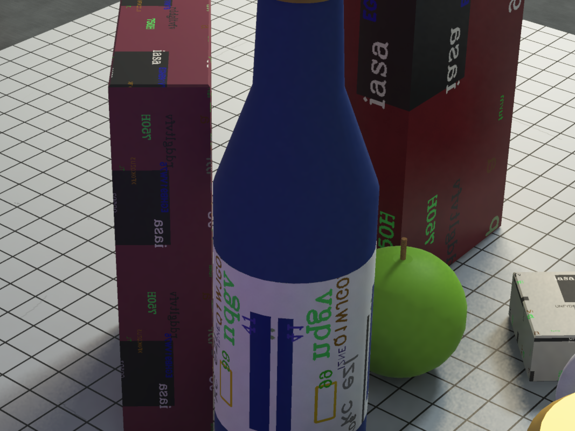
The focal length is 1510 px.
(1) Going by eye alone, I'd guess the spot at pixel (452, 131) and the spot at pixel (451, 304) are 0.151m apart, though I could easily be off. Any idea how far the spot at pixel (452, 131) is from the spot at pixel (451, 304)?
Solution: 0.098m
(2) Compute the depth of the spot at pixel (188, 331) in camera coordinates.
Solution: 0.615m
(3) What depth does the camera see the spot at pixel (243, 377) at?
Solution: 0.558m
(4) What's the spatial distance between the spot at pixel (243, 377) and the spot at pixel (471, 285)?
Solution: 0.216m
